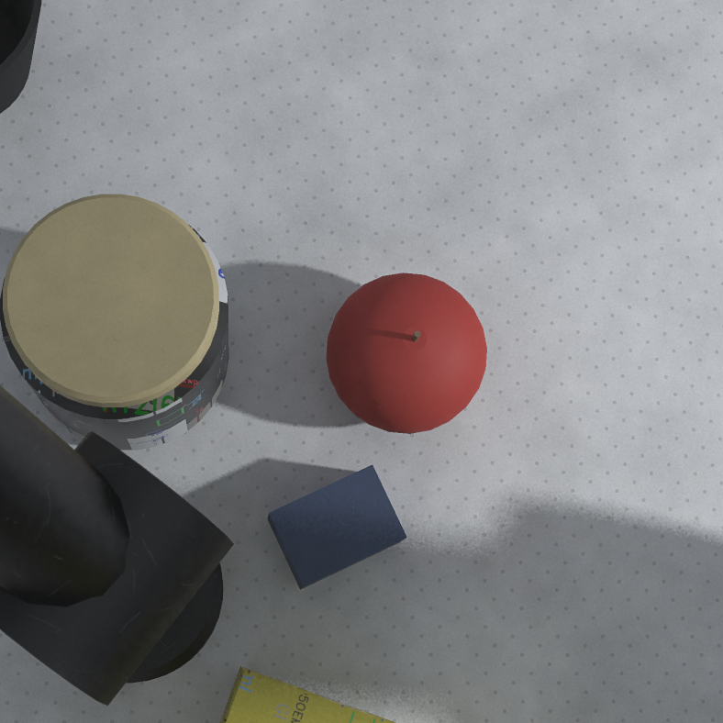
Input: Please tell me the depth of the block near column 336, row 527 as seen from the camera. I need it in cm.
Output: 68.3 cm.
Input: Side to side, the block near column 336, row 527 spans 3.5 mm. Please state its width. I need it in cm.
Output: Roughly 3.5 cm. The 3.5 mm figure must have the wrong number or unit.
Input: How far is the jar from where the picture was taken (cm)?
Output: 60.2 cm.
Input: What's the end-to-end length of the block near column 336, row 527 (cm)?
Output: 5 cm.
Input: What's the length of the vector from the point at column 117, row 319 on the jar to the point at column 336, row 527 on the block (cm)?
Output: 14.2 cm.
